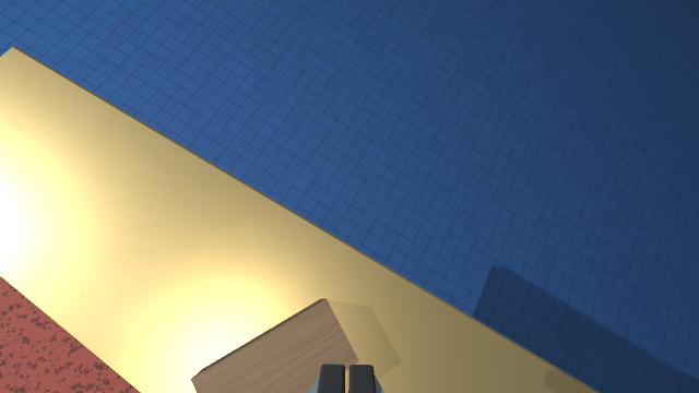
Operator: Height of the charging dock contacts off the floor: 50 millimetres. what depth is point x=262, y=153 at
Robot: approx. 1190 millimetres
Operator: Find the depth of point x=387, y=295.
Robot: approx. 233 millimetres
